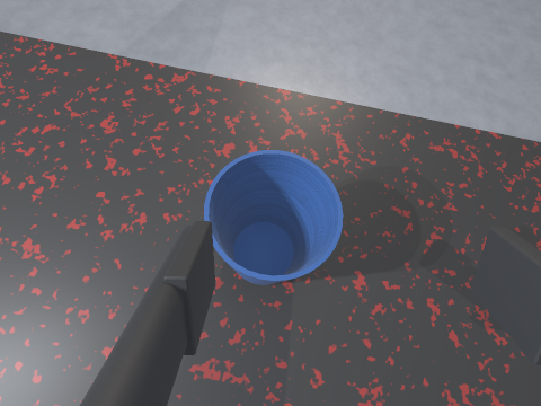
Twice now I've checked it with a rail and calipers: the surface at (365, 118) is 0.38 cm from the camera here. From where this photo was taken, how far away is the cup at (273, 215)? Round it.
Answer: 0.3 m.
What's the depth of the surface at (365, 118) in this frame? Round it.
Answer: About 0.38 m, going by the photo. Is 0.38 cm a typo?
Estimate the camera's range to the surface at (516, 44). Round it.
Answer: 1.34 m.
